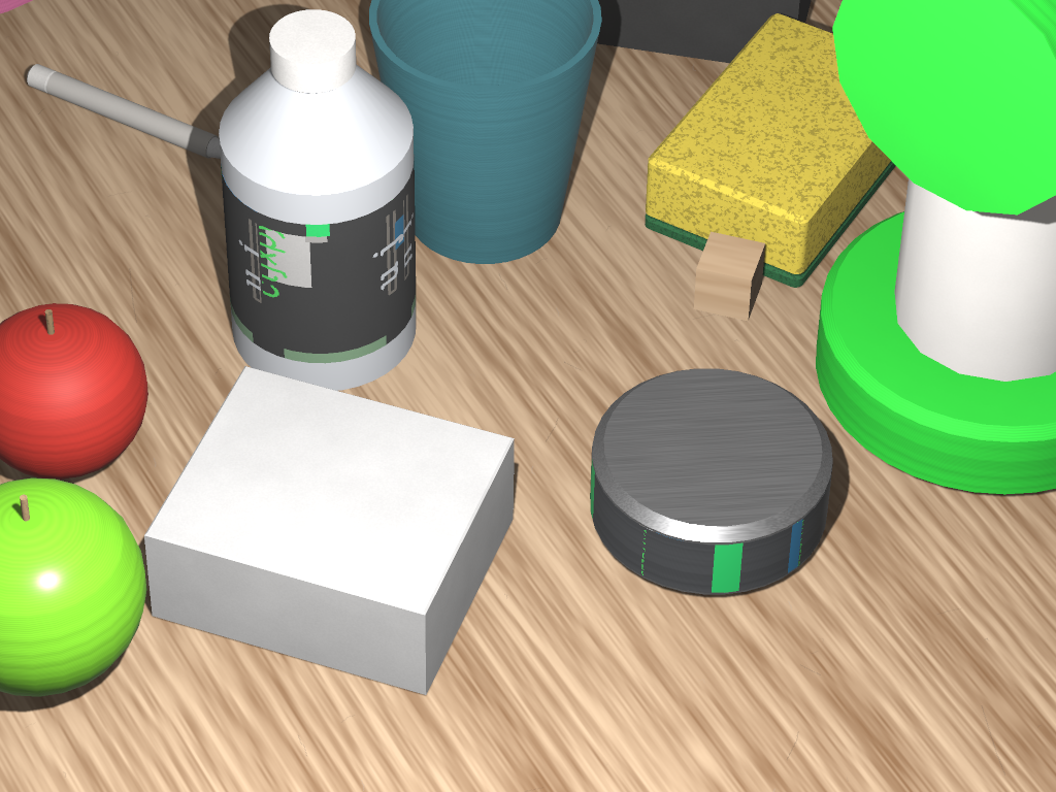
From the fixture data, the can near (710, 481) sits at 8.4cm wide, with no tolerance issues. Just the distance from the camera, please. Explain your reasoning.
Actual span = 8.4 cm, as given
Edge pixels: (590, 468), (828, 494)
Span in pixels = √((828 - 590)² + (494 - 468)²) = 239 px
Focal length ≈ 3390 px
Depth = focal length · actual span / span in pixels = 3390 · 8.4 / 239 = 119.1 cm
